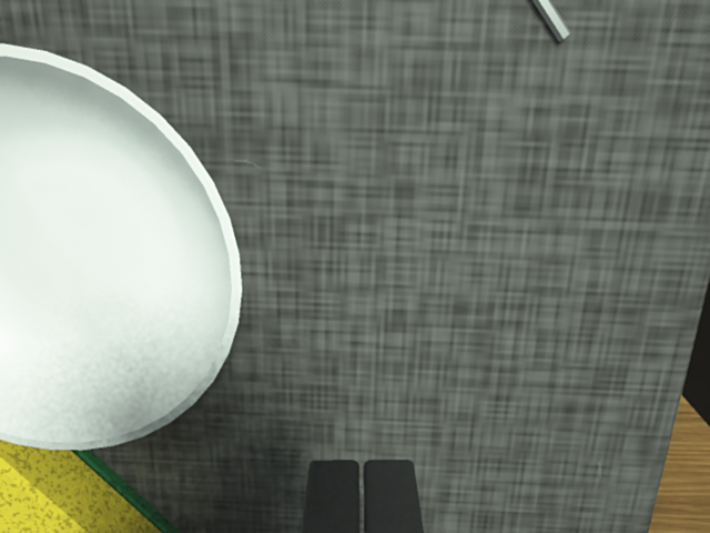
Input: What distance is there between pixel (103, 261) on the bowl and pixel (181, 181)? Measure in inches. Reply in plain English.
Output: That's roughly 1.9 inches.
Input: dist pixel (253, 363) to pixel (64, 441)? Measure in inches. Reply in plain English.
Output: Close to 2.7 inches.
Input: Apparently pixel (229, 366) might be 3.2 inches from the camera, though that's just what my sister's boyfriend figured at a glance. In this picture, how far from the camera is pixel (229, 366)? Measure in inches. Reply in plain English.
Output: Depth: 8.8 inches.
